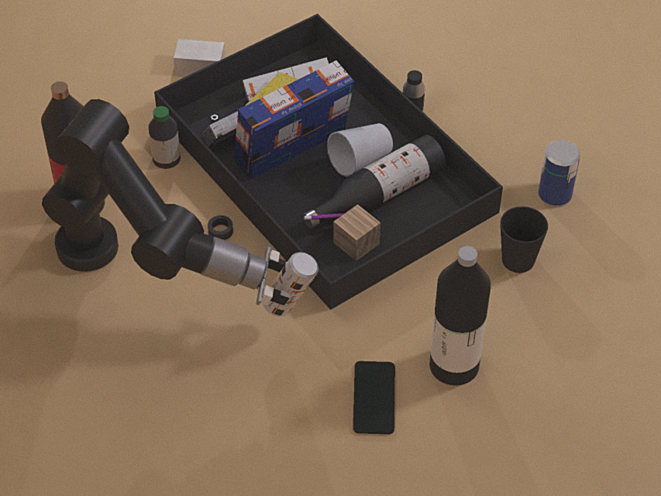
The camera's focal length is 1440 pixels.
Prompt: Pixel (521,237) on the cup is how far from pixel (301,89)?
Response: 0.5 m.

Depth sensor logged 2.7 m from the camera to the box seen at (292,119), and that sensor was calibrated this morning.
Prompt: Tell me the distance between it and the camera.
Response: 2.7 m.

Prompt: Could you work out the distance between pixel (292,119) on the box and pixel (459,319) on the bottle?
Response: 0.58 m.

